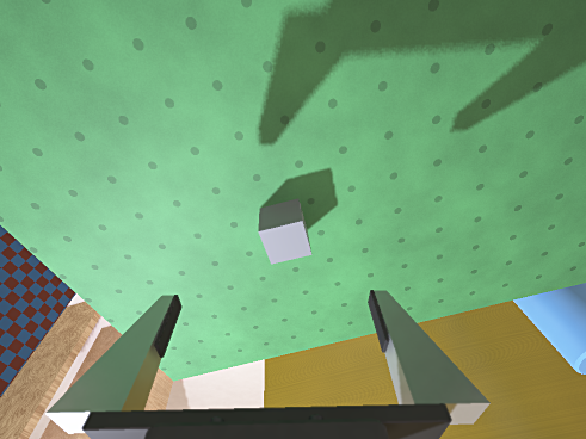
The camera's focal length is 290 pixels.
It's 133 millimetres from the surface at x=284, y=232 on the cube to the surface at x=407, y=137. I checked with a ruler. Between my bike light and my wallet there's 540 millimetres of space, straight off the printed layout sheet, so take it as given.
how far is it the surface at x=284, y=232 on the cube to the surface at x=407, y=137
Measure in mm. 133 millimetres
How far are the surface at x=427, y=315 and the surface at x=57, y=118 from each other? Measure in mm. 449 millimetres
